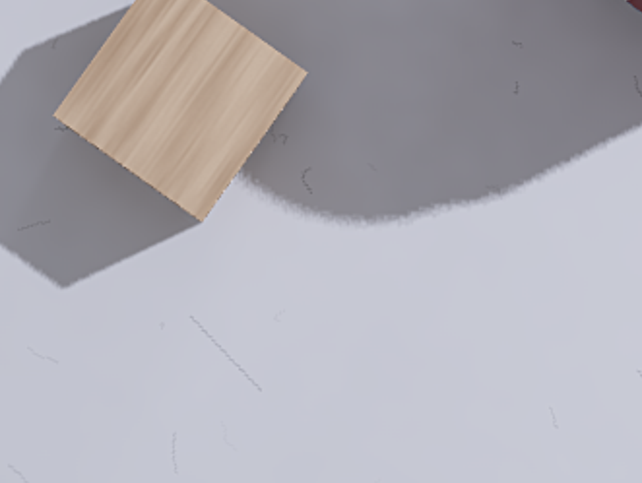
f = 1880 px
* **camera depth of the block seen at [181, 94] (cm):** 39.4
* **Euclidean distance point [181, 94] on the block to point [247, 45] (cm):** 1.7
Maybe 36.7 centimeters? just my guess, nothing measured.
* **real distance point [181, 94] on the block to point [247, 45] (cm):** 1.7
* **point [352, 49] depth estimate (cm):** 43.5
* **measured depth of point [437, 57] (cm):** 43.6
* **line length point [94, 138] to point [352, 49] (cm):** 7.3
